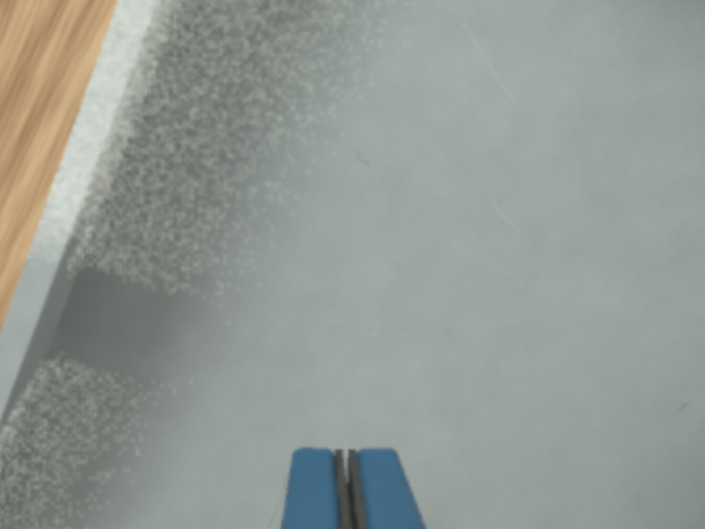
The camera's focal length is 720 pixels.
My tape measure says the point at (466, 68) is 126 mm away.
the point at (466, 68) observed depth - 126 mm
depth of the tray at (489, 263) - 140 mm
